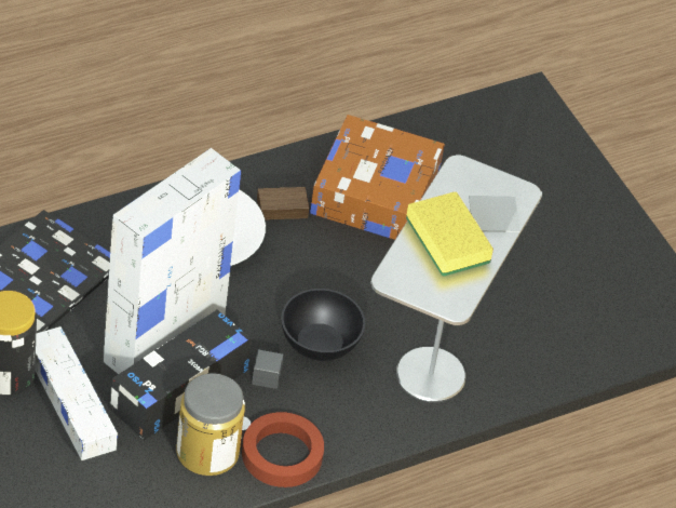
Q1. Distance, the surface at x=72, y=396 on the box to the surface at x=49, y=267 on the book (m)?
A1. 0.26

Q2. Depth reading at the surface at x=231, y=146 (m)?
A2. 5.51

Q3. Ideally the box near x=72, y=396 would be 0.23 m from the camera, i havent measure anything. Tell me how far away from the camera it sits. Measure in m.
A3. 3.9

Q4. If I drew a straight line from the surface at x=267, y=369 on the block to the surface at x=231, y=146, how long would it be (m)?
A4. 1.58

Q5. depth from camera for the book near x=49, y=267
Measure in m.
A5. 4.09

